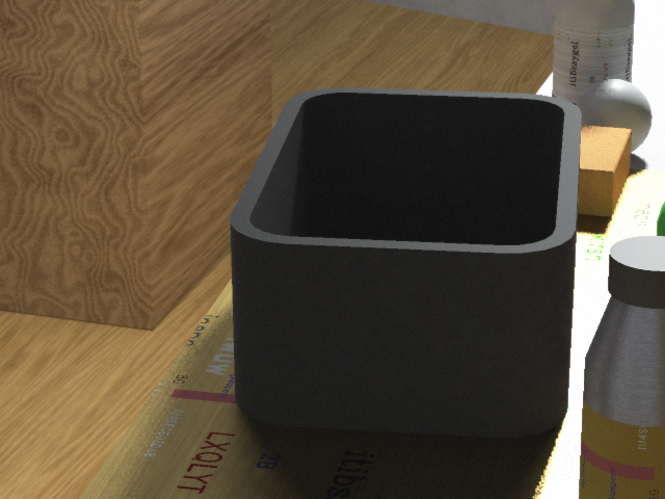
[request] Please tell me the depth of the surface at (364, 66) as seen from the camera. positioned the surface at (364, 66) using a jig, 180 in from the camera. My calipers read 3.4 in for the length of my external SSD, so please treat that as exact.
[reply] 180 in
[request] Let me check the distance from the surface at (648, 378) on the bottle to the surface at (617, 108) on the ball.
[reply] 18.8 in
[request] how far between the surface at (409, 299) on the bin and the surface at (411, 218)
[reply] 8 in
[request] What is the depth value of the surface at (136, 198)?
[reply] 124.6 in
